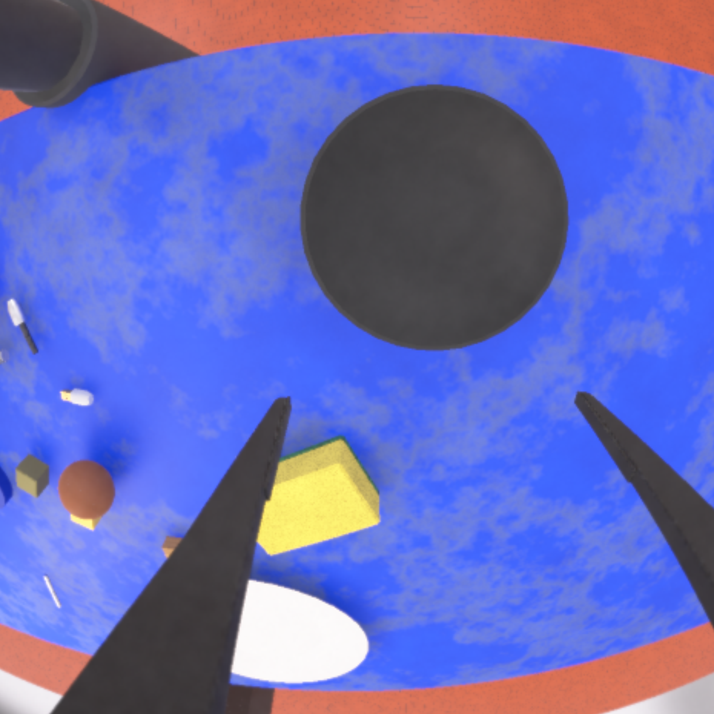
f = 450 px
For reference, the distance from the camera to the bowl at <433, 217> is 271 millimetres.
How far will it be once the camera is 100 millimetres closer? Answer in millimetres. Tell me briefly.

That comes to 171 millimetres.

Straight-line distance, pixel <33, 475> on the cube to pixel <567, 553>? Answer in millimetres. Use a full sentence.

A straight line from pixel <33, 475> on the cube to pixel <567, 553> would be 560 millimetres long.

